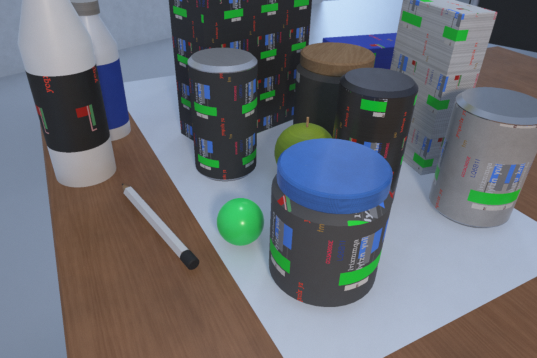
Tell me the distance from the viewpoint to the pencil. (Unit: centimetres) It's 36.5 cm away.
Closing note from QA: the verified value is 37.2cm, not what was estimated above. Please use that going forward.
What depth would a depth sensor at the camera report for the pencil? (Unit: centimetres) It's 37.2 cm.
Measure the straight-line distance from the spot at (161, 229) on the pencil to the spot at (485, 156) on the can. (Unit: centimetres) 28.1 cm
